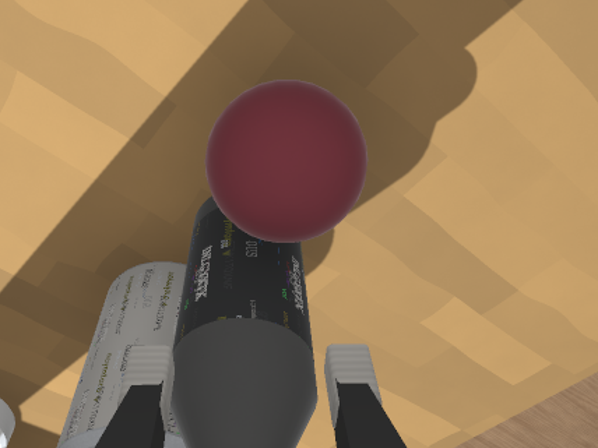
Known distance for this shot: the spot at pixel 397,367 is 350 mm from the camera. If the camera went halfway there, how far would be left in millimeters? 175 mm
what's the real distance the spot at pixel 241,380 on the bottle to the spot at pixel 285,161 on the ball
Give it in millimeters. 76 mm
